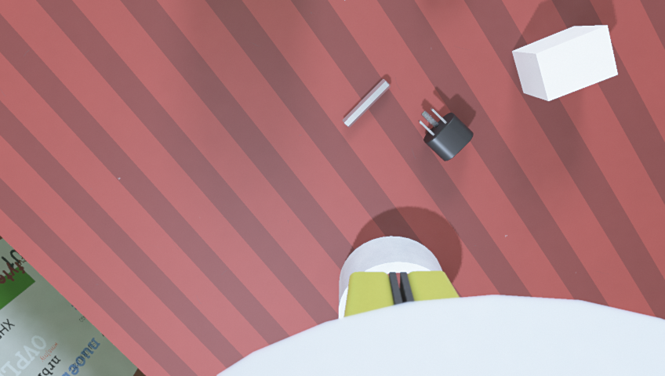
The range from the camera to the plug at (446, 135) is 34.8 cm.
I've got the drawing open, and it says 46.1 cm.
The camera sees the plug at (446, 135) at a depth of 46.1 cm.
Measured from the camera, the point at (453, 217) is 52.6 cm away.
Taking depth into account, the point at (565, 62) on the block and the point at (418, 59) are 13.6 cm apart.
